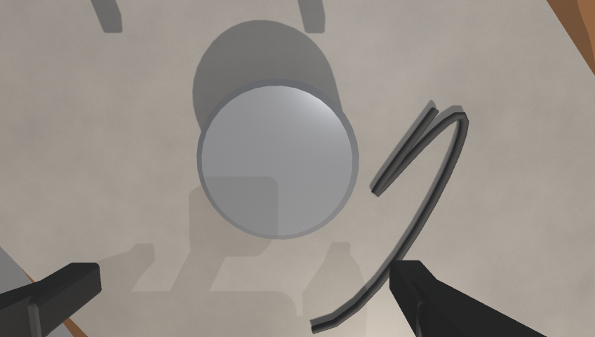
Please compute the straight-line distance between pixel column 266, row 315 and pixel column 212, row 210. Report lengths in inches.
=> 3.2 inches
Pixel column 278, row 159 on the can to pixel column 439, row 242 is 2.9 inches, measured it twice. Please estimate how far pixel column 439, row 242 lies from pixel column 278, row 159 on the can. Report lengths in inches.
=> 2.9 inches
